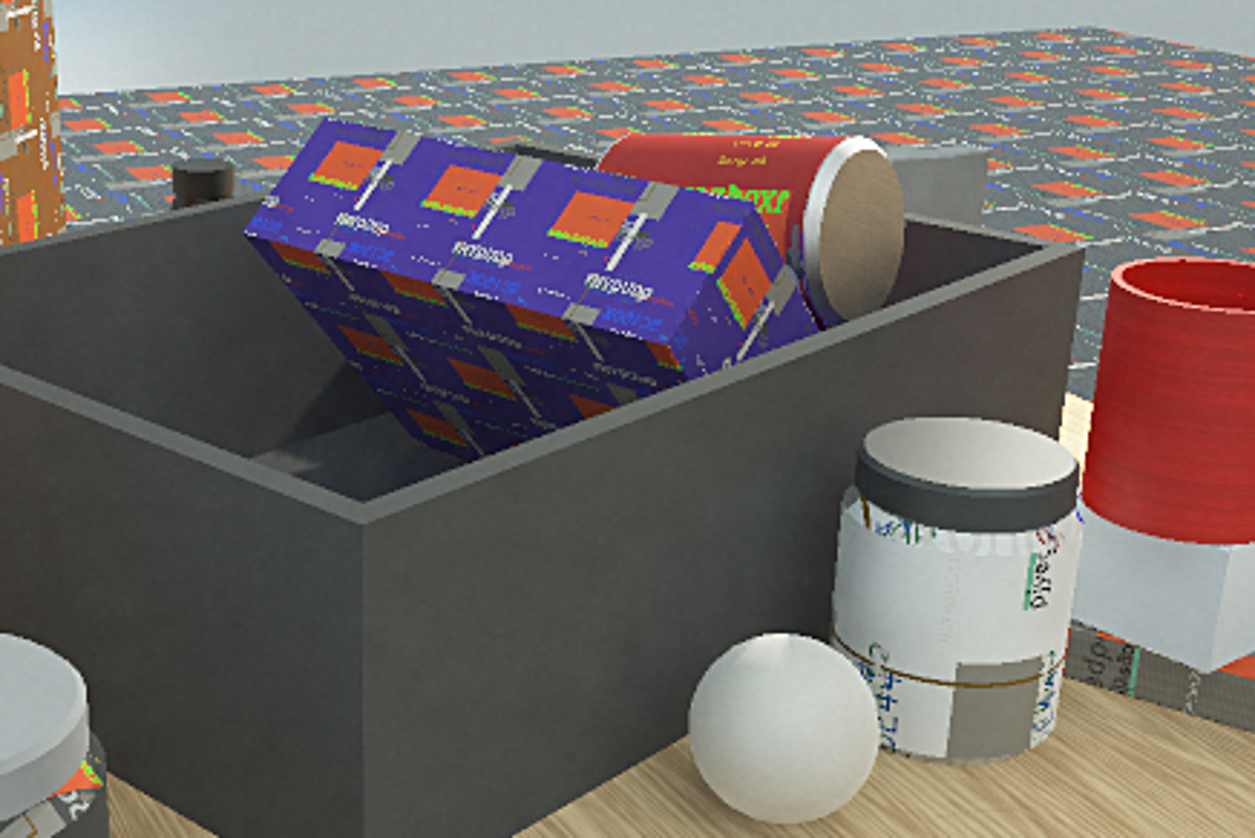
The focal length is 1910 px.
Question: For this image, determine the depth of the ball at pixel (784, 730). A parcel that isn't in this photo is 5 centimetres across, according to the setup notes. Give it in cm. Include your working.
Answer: Actual size ≈ 5.5 cm
Edges: (717, 661), (851, 796)
Size in pixels = √((851 - 717)² + (796 - 661)²) = 190 px
Distance from the camera = focal length × actual size / size in pixels = 1910 × 5.5 / 190 = 55.3 cm
